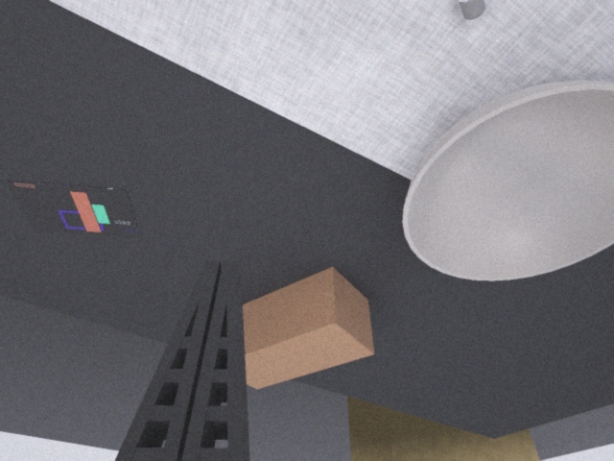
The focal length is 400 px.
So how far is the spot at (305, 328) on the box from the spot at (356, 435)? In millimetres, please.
1268 millimetres
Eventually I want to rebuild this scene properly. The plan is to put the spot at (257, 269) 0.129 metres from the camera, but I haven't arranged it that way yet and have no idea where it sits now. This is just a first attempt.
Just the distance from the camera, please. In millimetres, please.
368 millimetres
